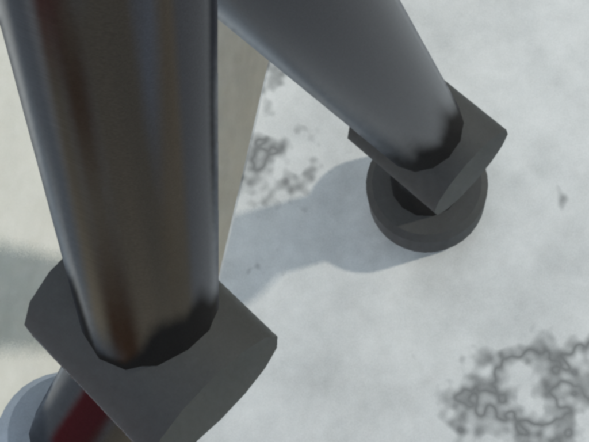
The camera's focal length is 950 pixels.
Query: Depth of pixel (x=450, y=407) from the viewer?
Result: 0.571 m
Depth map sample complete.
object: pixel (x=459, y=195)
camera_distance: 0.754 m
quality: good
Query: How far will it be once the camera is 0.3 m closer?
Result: 0.454 m
